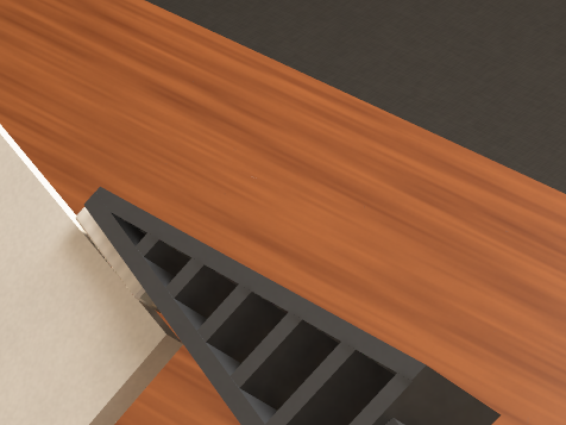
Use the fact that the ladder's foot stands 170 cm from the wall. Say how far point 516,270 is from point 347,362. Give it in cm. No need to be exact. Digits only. 56
